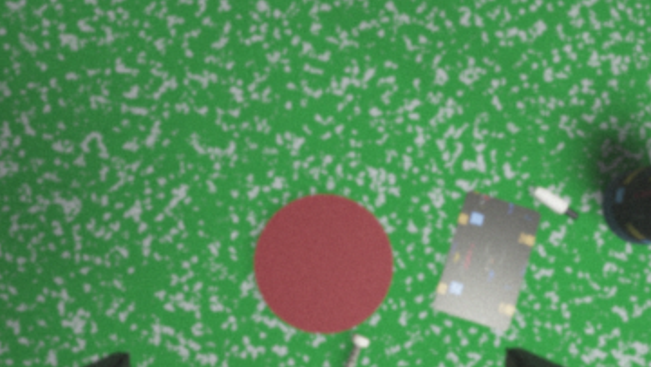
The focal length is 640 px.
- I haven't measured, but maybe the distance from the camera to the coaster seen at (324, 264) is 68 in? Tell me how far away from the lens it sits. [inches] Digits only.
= 17
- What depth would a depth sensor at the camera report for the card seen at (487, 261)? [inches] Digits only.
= 17.3
